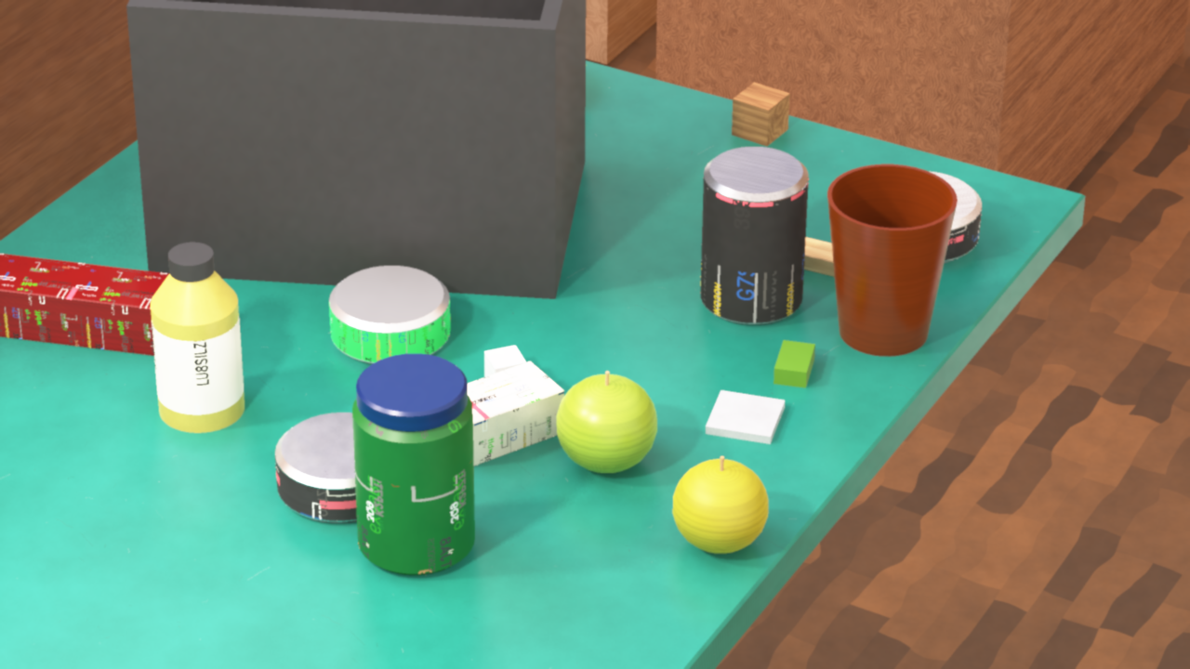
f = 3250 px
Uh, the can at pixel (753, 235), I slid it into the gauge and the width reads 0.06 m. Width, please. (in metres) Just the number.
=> 0.06
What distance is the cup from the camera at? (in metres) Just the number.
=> 1.82
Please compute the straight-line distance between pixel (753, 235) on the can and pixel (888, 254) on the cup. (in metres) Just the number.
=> 0.08
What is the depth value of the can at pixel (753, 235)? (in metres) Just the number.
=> 1.86
